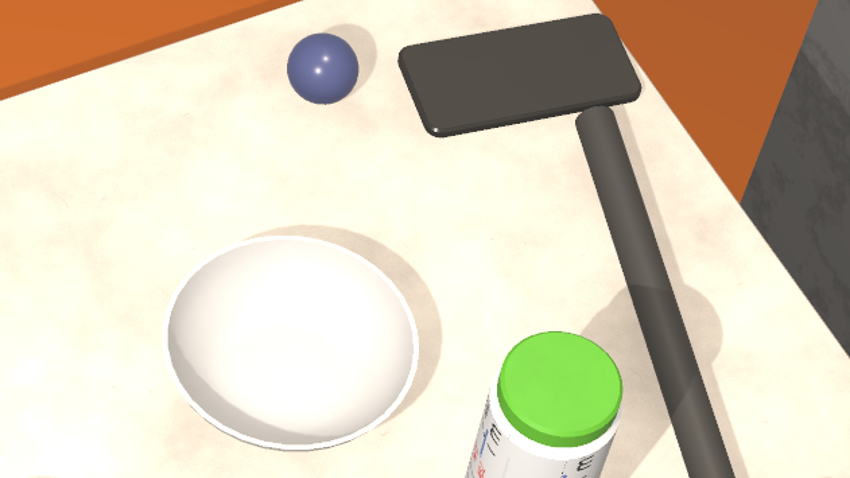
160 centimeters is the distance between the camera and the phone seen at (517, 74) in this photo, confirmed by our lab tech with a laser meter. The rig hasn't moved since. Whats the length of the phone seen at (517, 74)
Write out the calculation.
Depth = 160.0 cm (from the question)
Endpoints: (411, 94), (626, 55)
Span in pixels = √((626 - 411)² + (94 - 55)²) = 219 px
Focal length ≈ 2650 px
Physical span = depth × span in pixels / focal length = 160.0 × 219 / 2650 = 13.2 cm
